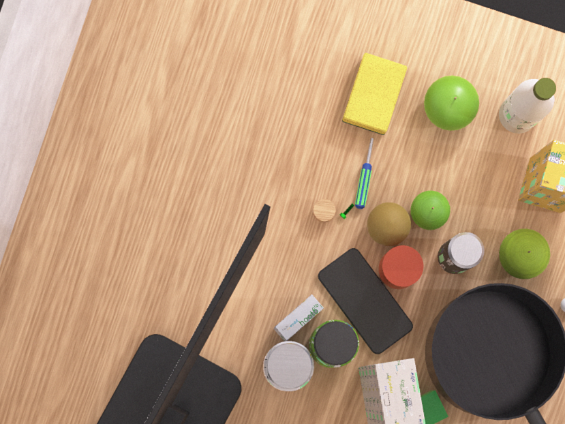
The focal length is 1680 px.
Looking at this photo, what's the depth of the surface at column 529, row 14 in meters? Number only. 3.49
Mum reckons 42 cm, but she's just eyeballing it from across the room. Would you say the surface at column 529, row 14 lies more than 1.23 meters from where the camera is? yes
